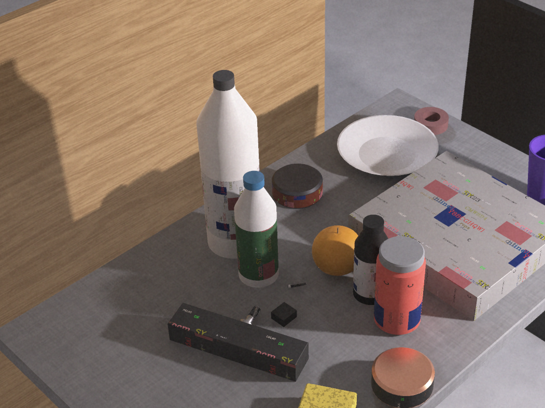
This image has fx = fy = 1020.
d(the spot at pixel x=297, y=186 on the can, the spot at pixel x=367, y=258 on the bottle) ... 26 cm
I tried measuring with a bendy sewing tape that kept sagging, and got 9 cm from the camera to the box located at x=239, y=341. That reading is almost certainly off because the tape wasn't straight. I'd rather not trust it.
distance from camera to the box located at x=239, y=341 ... 141 cm
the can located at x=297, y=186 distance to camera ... 167 cm
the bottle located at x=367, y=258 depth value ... 145 cm
